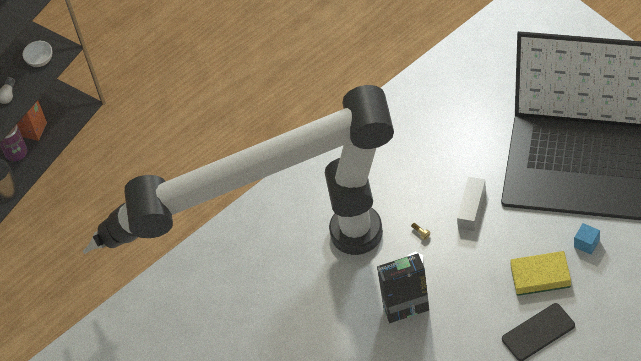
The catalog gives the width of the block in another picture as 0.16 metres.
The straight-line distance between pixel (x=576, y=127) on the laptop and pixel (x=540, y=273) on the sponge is 0.39 metres.
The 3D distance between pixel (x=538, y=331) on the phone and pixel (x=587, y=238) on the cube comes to 0.23 metres.
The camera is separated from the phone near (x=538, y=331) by 3.6 metres.
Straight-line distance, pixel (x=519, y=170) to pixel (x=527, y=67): 0.22 metres.
